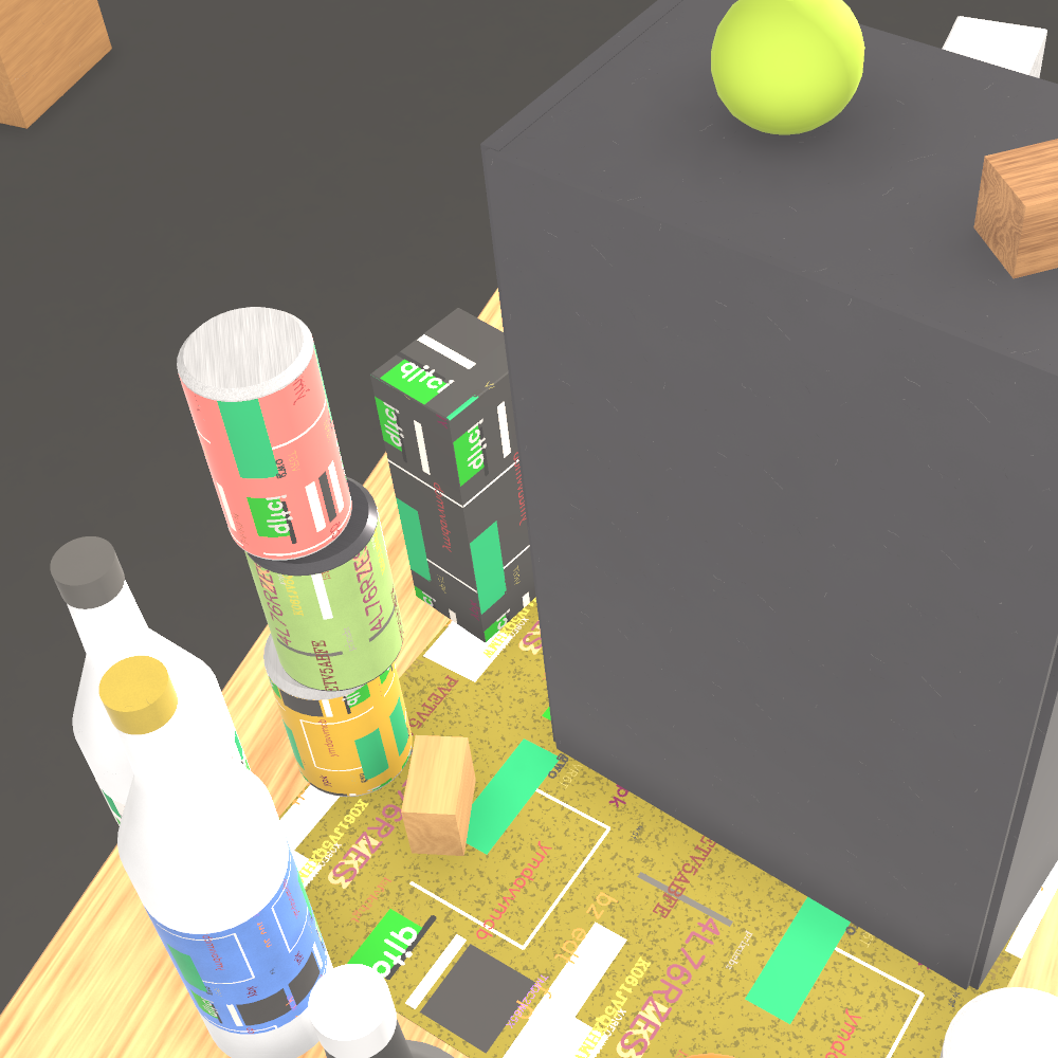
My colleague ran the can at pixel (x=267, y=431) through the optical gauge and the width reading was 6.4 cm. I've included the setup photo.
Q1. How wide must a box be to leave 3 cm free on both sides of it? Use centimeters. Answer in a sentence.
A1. That comes to 12.4 cm.

